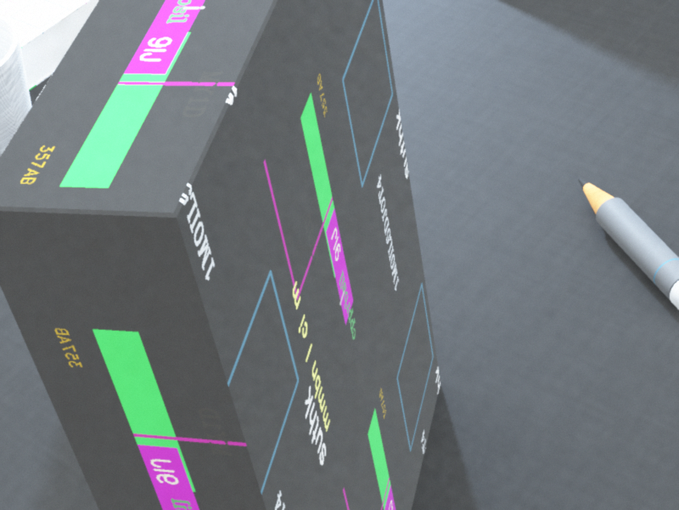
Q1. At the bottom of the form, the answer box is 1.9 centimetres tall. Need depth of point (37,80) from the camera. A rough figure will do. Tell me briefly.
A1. Depth: 89 centimetres.

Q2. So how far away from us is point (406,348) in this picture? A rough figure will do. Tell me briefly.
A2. Roughly 57 centimetres from the viewpoint.

